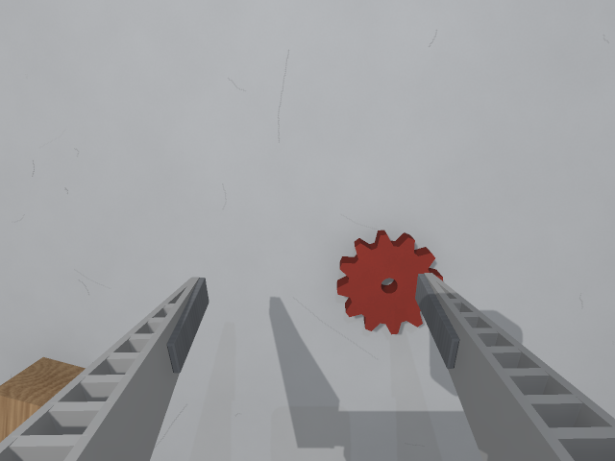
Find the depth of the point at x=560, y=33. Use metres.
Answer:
roughly 0.167 m
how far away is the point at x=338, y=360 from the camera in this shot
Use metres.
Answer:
roughly 0.209 m
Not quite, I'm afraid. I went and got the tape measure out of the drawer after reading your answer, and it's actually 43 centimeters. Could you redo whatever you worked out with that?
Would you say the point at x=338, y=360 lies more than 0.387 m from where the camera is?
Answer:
yep
